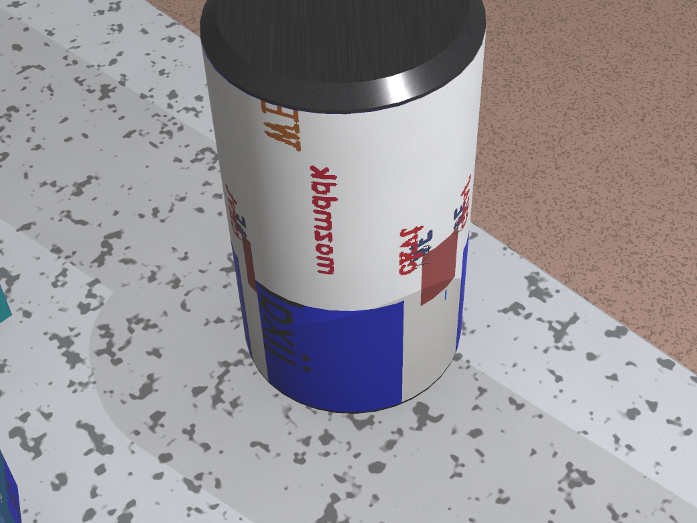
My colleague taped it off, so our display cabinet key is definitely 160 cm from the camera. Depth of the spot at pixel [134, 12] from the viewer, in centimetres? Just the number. 46.1
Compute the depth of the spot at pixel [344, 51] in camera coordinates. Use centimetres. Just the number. 24.4
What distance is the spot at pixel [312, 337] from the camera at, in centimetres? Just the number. 29.9
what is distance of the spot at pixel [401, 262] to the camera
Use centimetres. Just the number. 27.8
